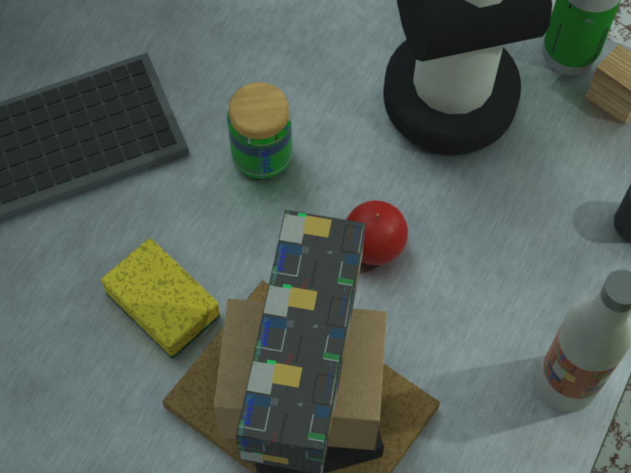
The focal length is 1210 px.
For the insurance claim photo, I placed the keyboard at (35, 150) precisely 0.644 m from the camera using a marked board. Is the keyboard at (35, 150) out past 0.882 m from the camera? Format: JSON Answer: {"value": false}
